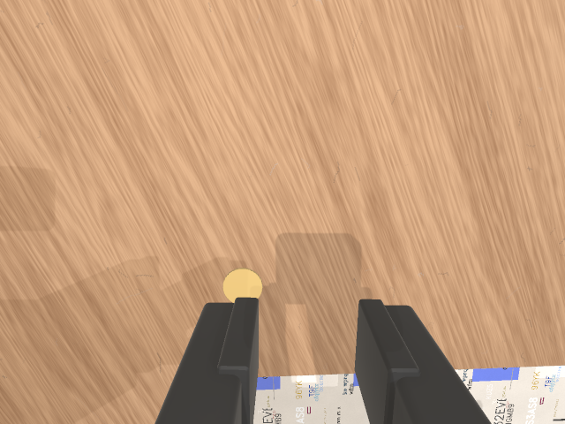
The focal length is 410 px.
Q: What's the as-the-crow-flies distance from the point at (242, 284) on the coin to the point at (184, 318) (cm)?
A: About 4.1 centimeters.
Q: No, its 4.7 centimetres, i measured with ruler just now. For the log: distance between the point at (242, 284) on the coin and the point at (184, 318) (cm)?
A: 4.7 centimeters.
